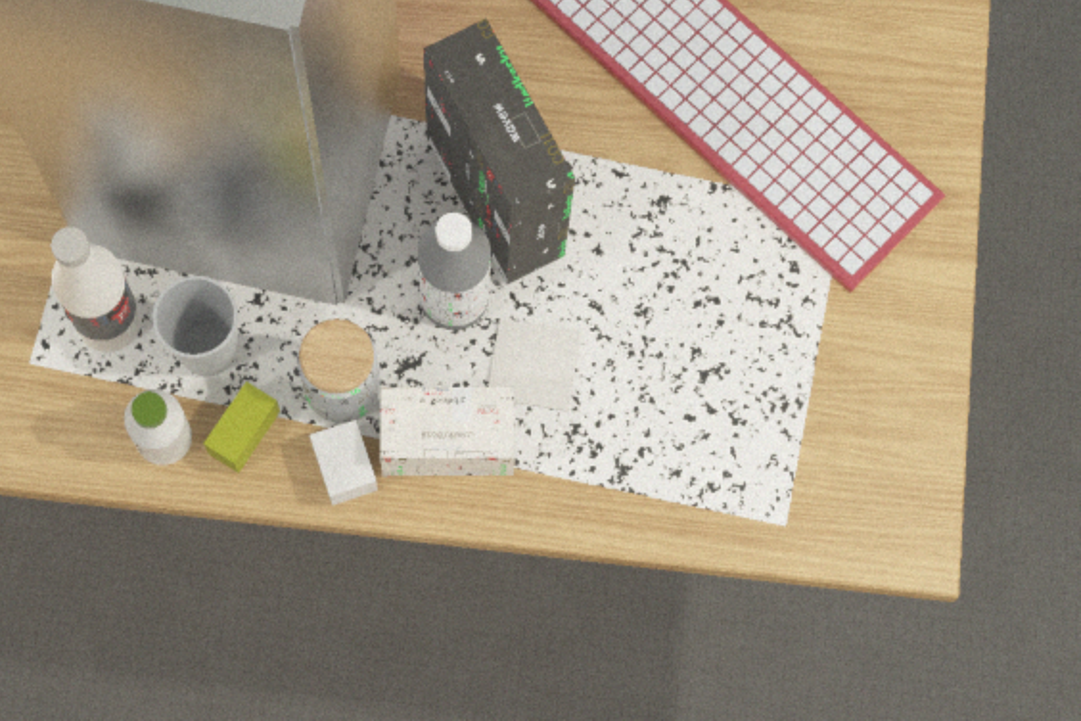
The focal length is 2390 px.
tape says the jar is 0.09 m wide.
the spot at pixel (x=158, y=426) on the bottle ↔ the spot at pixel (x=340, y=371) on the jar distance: 0.22 m.
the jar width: 0.09 m.
